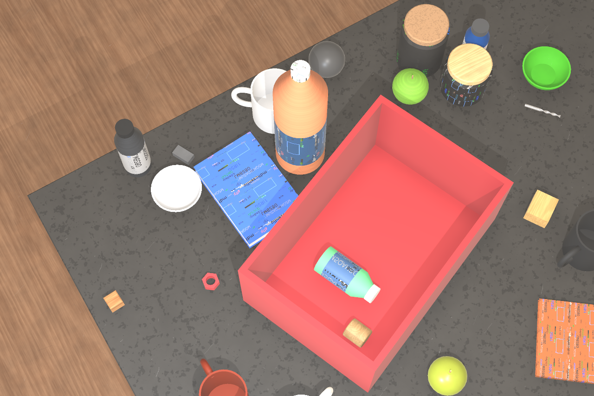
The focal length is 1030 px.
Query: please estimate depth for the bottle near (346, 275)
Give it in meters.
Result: The distance between the lens and the bottle near (346, 275) is 1.71 metres.
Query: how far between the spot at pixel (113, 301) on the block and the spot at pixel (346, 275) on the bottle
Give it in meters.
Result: The segment joining the spot at pixel (113, 301) on the block and the spot at pixel (346, 275) on the bottle has a length of 0.39 metres.
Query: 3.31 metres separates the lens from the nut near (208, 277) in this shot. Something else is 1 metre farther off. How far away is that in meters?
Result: It works out to 4.31 metres.
